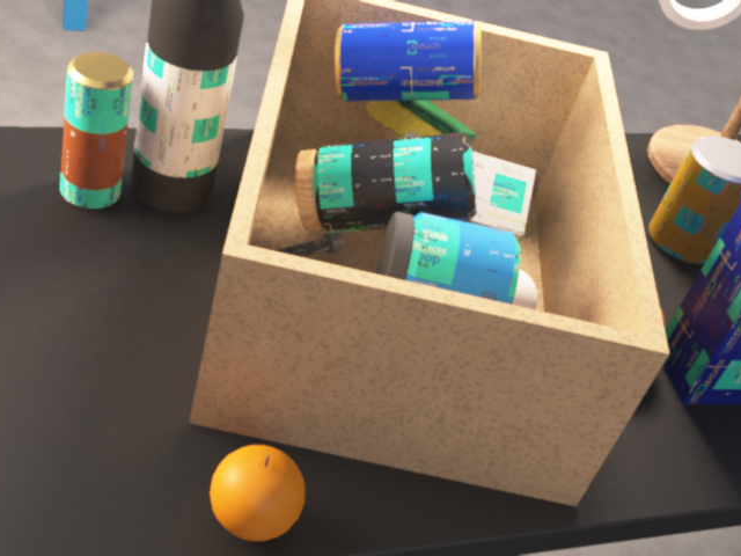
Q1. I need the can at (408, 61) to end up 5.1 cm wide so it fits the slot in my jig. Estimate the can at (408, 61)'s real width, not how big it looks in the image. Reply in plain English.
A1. 6.4 cm or so.

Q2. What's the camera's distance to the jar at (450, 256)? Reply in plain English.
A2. The camera is 79.7 cm from the jar at (450, 256).

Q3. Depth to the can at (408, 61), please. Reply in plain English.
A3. 91.2 cm or so.

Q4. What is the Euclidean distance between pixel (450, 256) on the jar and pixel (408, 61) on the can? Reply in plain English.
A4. 20.2 cm

